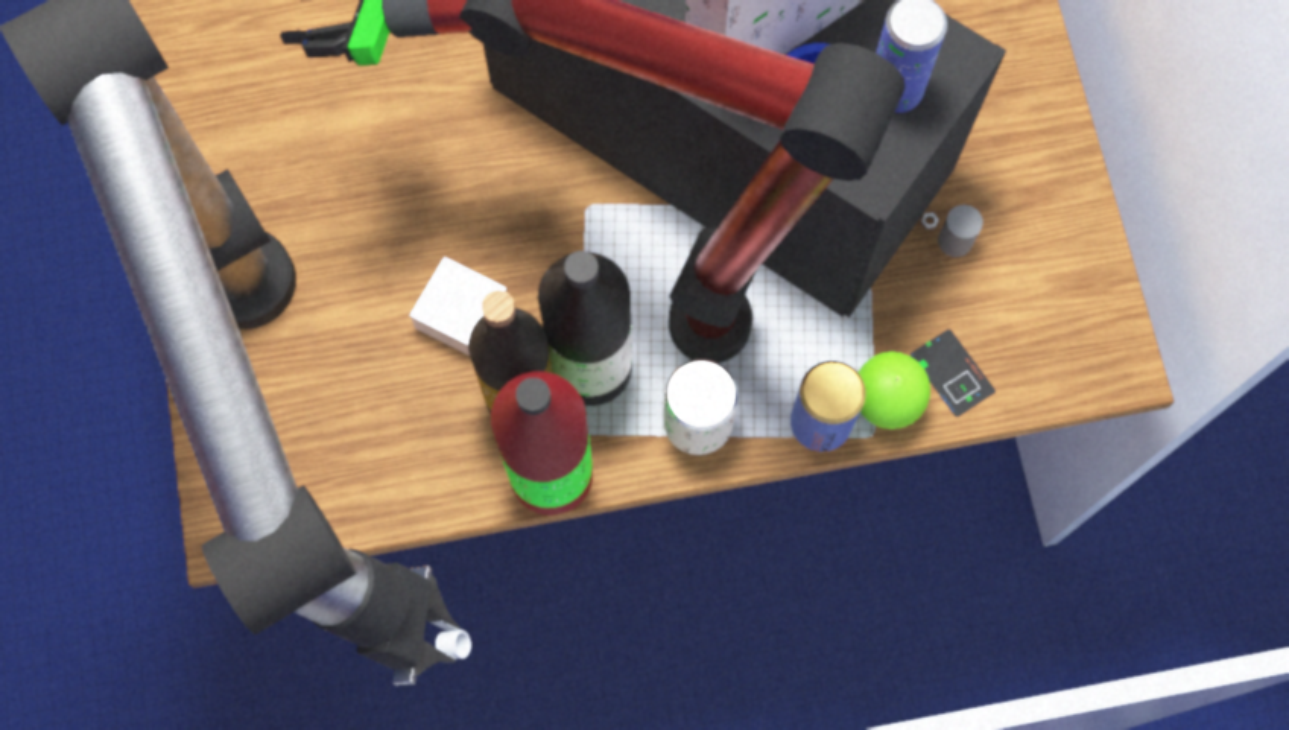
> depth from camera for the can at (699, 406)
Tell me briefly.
Close to 5.5 feet.
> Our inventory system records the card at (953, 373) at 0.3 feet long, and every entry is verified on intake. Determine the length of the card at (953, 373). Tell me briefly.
Based on your figure, 0.3 feet.
